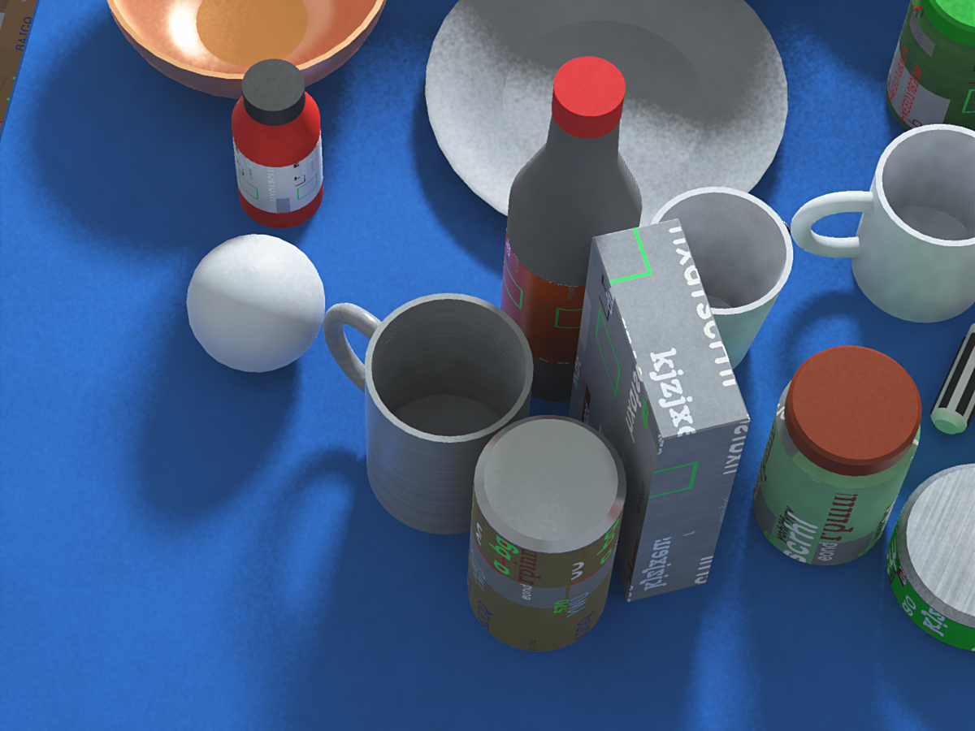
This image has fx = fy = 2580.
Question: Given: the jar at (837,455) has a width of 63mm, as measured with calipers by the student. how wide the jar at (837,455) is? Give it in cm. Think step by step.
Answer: Real size ~ 6.3 cm (as stated)
No estimate is needed, so the answer is 6.3 cm.
